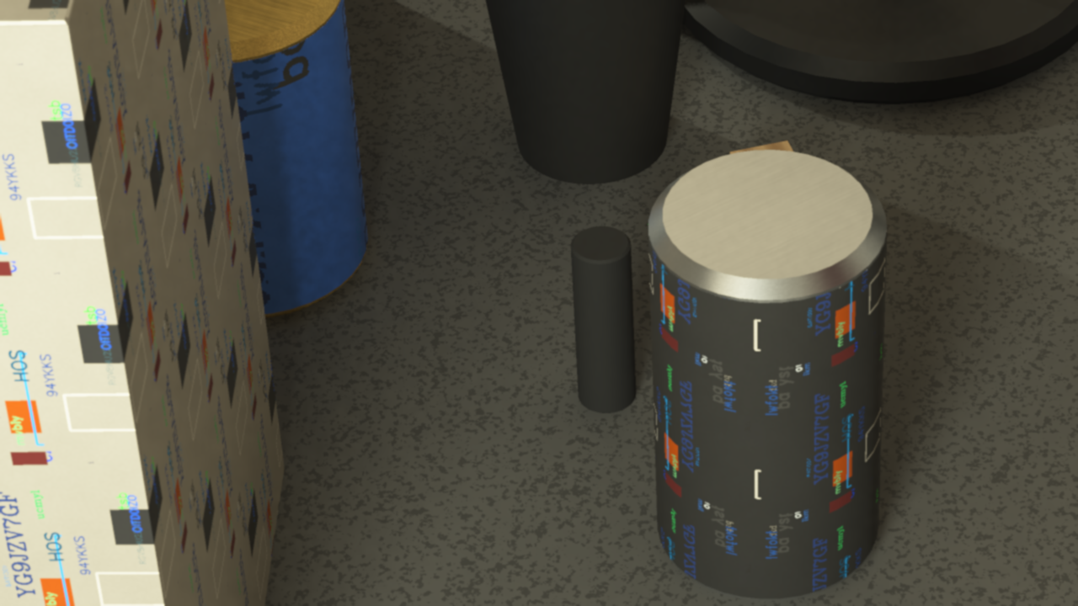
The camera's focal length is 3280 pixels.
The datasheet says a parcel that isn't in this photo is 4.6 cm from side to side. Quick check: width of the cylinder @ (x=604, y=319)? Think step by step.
Distance from the camera ≈ 100.9 cm
Opposite edges: (575, 320), (633, 318)
Size in pixels = sqrt((633 - 575)^2 + (320 - 318)^2) = 58 px
Physical size = distance from the camera * size in pixels / focal length = 100.9 * 58 / 3280 = 1.8 cm
